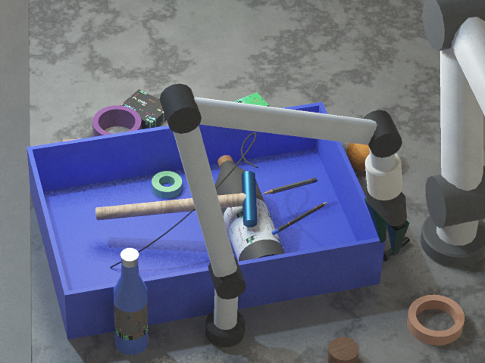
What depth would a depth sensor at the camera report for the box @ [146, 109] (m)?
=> About 3.43 meters.
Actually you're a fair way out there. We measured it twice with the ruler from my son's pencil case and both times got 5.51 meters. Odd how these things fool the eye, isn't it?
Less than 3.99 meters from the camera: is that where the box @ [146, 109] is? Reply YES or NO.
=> NO
